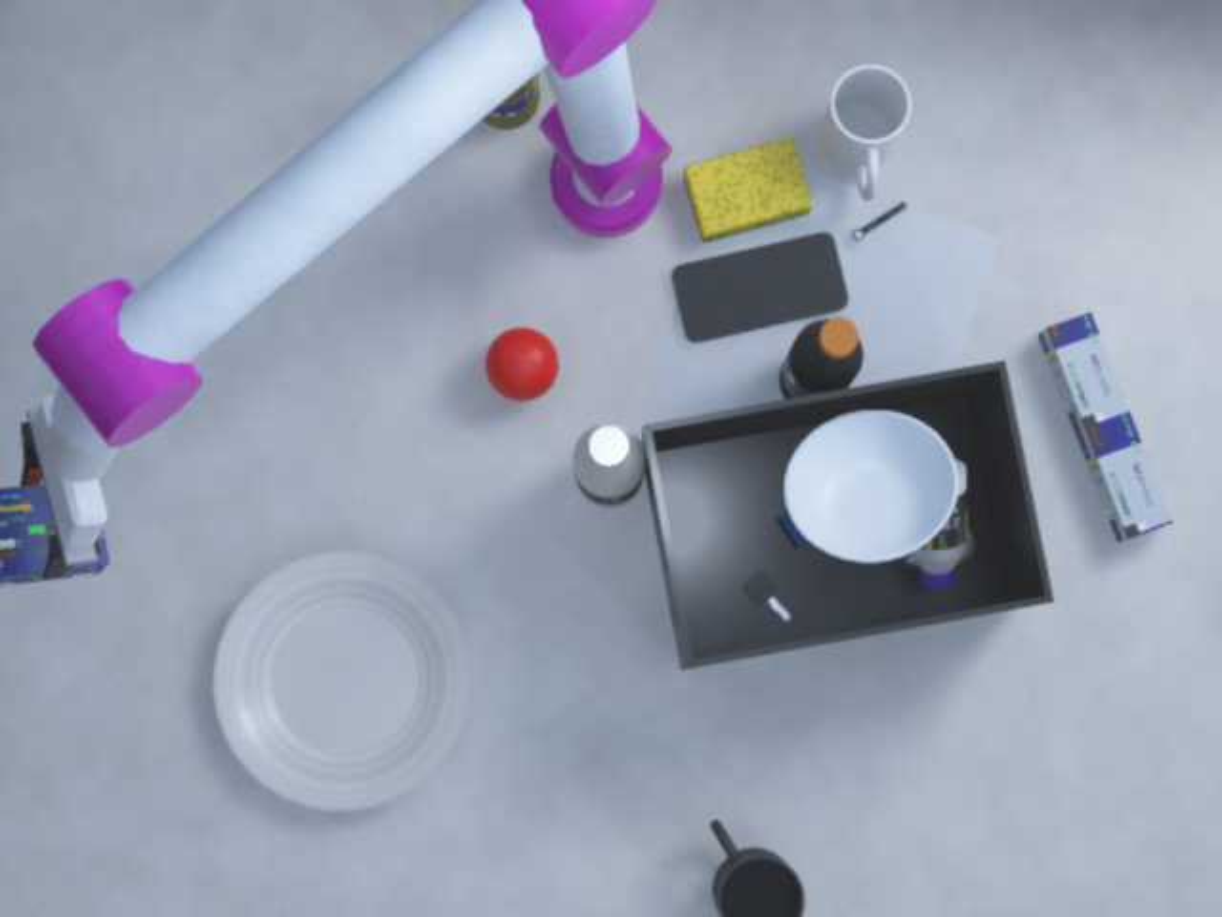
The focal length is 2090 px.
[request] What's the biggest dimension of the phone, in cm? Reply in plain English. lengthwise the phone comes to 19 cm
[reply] The overall length of the phone works out to 19 cm.
